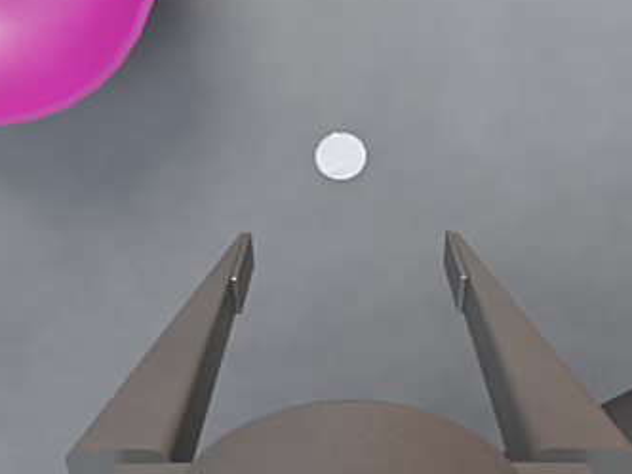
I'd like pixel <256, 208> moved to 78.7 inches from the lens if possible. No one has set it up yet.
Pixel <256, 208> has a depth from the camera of 11.1 inches.
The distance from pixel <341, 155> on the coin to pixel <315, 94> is 1.4 inches.
